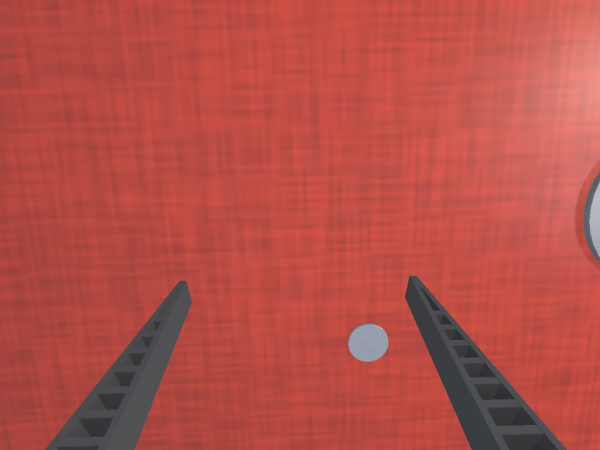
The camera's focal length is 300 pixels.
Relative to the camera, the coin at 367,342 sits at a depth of 7.4 inches.
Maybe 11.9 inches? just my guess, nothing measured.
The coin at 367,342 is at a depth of 7.4 inches.
